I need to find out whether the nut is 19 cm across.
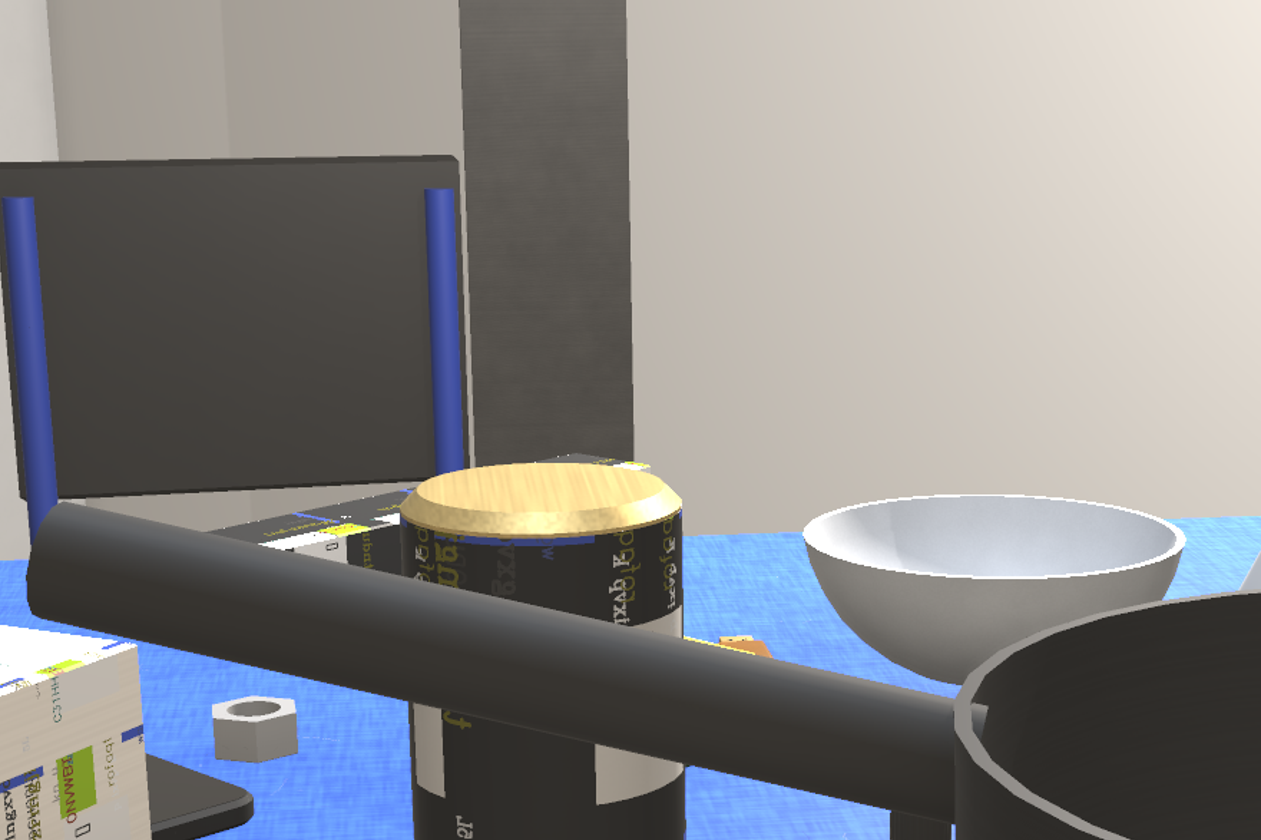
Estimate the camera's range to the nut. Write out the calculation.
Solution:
True size ≈ 2.5 cm
Opposite edges: (213, 732), (296, 726)
Size in pixels = √((296 - 213)² + (732 - 726)²) = 83 px
Focal length ≈ 2450 px
Distance = focal length · true size / size in pixels = 2450 · 2.5 / 83 = 73.8 cm
